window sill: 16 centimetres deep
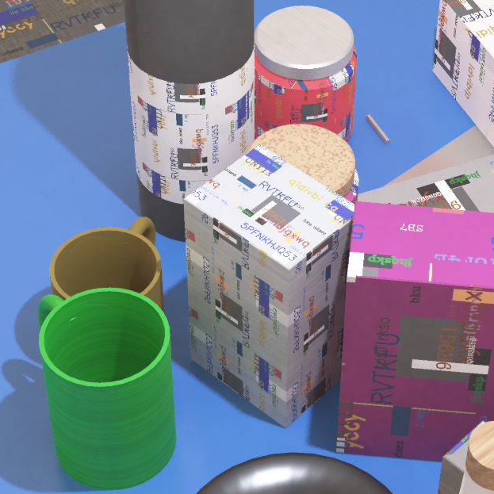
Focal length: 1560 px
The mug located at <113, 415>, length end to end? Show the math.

Distance ~ 99.4 cm
Edges: (101, 288), (113, 489)
Size in the image = sqrt((113 - 101)**2 + (489 - 288)**2) = 201 px
Physical size = distance * size in the image / focal length = 99.4 * 201 / 1560 = 12.8 cm
